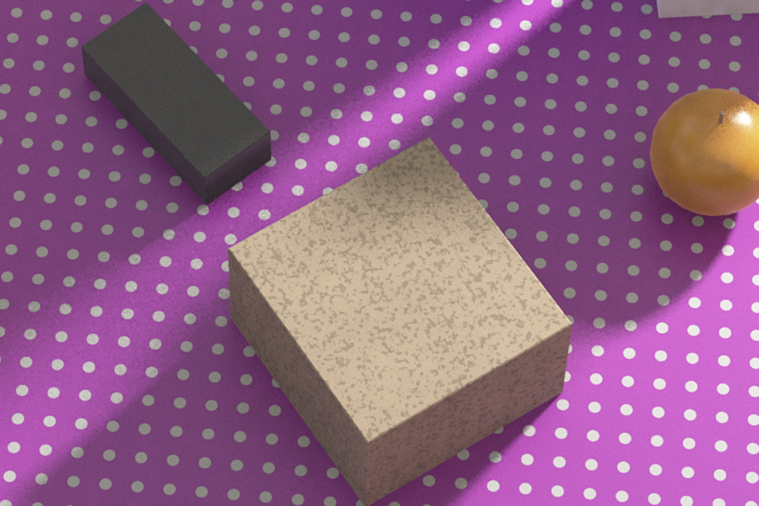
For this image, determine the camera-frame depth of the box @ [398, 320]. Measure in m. 1.93 m
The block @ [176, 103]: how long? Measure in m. 0.12 m
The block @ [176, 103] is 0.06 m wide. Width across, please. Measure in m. 0.06 m
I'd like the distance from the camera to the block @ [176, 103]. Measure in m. 2.15 m
